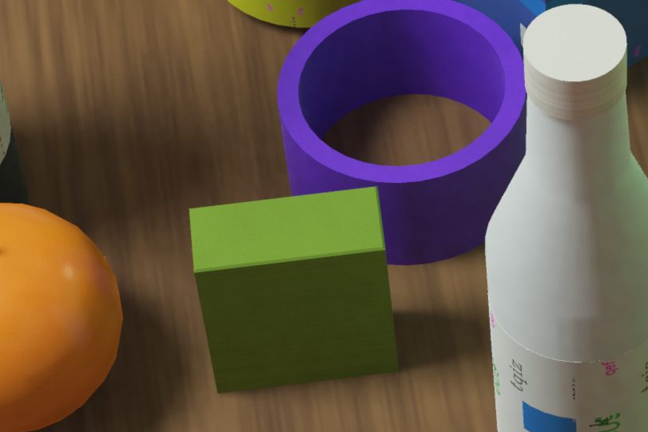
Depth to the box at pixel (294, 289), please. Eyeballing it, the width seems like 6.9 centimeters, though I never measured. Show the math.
True size ~ 6.5 cm
Opposite edges: (200, 301), (389, 278)
Size in pixels = sqrt((389 - 200)**2 + (301 - 278)**2) = 190 px
Focal length ~ 3080 px
Depth = focal length * true size / size in pixels = 3080 * 6.5 / 190 = 105.4 cm
